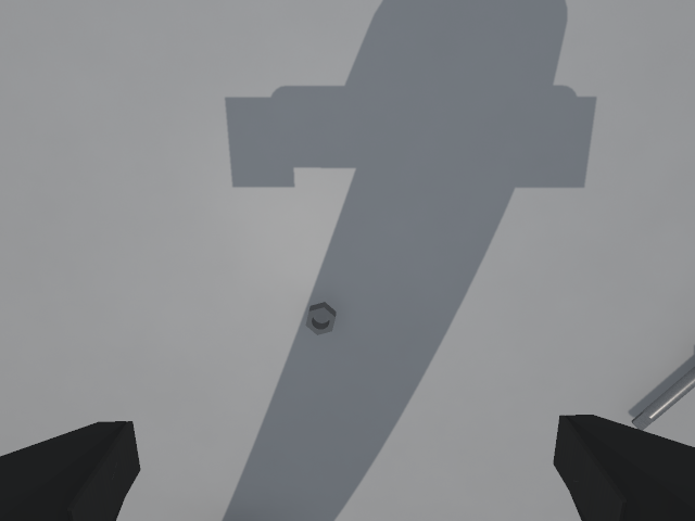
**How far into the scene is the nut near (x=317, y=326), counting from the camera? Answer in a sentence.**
Its depth is about 291 mm.

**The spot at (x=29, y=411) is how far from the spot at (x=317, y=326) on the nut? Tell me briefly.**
Roughly 203 mm.

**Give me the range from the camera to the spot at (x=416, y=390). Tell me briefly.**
Maybe 309 mm.

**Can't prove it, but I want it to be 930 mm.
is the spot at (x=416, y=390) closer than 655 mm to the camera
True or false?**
True.

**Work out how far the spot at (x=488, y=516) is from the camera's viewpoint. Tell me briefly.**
About 339 mm.

